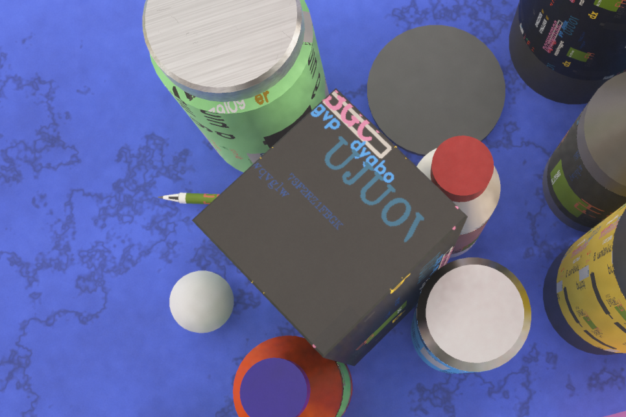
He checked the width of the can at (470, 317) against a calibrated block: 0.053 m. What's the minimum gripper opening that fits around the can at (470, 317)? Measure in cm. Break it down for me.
Real span ~ 5.3 cm (from the question)
So the width is 5.3 cm.
